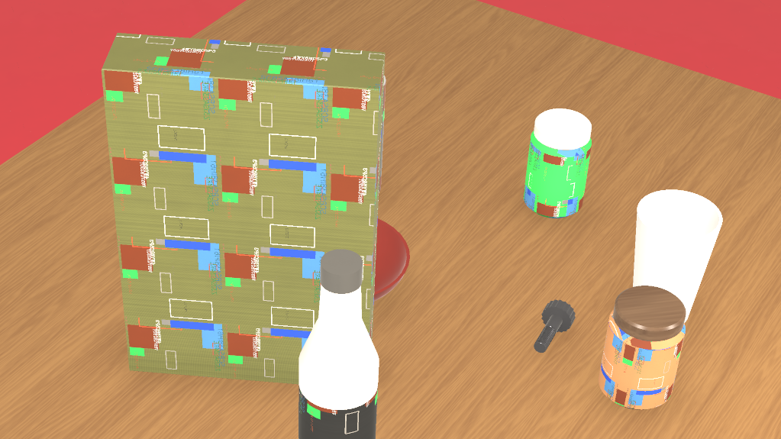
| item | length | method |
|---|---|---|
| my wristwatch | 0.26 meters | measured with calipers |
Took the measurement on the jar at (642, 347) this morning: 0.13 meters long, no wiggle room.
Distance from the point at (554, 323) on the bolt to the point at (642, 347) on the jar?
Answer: ~0.15 meters.
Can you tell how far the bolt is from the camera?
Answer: ~1.67 meters.
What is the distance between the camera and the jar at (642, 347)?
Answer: ~1.54 meters.
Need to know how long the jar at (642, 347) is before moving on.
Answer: 0.13 meters.
